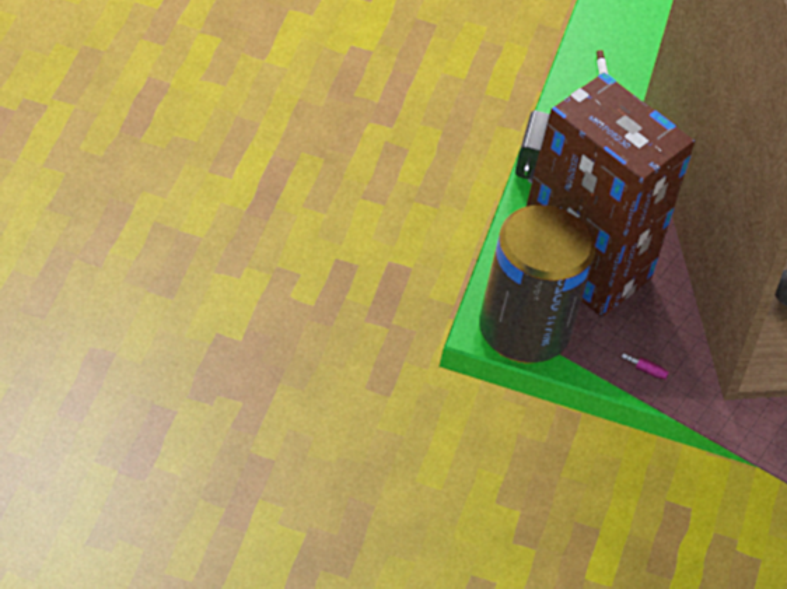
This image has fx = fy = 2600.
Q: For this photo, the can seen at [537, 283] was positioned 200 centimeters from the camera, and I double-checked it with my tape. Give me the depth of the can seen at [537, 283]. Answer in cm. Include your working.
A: Depth = 200.0 cm (your figure)
So the depth is 200.0 cm.
